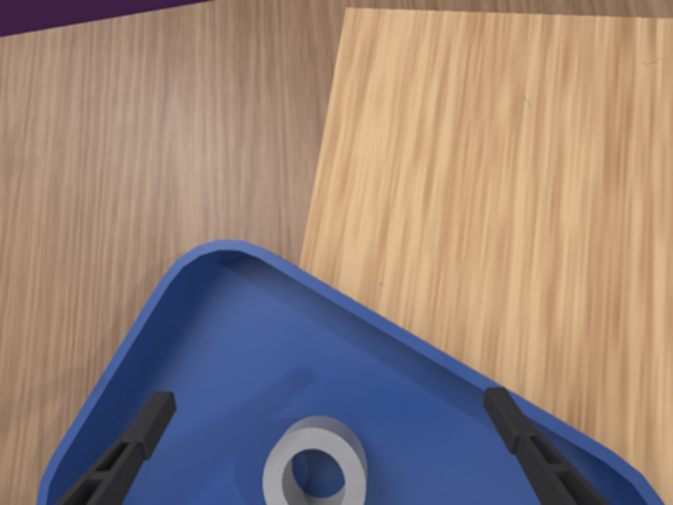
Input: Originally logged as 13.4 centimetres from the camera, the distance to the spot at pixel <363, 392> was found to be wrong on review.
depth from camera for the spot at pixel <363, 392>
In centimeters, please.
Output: 18.7
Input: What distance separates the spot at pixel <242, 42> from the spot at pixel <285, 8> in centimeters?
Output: 3.9
